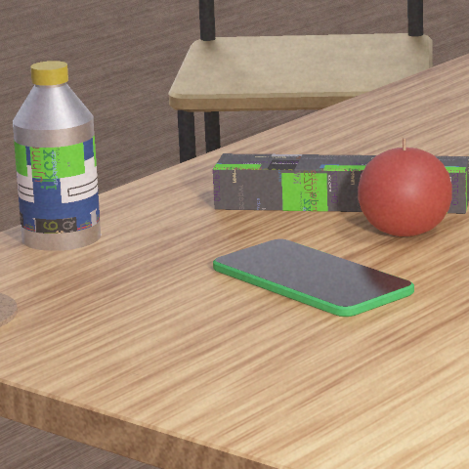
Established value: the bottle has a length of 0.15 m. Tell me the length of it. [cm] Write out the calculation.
True size ~ 15.0 cm (from the question)
Answer: 15.0 cm
